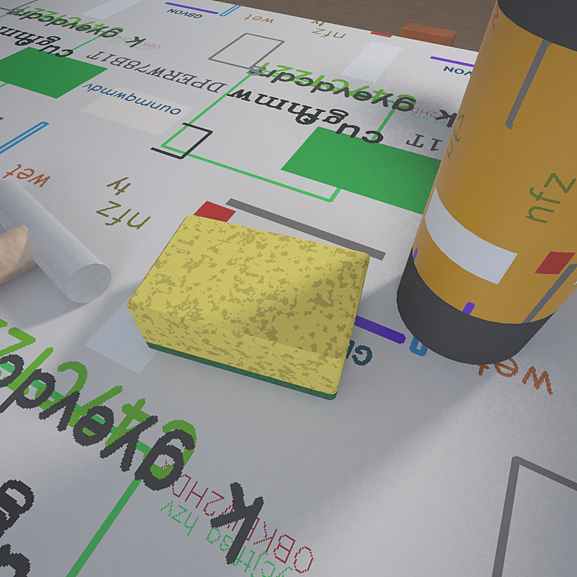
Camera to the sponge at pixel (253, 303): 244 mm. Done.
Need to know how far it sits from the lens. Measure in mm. 244
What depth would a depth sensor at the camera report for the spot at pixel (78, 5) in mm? 688
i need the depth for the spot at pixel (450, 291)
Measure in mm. 237
